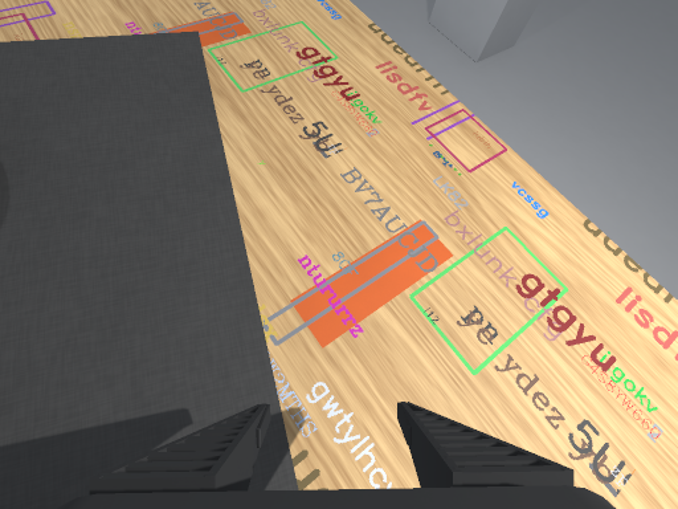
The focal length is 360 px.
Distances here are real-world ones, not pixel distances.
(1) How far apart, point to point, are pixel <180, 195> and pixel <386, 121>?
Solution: 18.4 centimeters
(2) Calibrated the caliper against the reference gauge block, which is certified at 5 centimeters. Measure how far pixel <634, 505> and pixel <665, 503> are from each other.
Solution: 2 centimeters
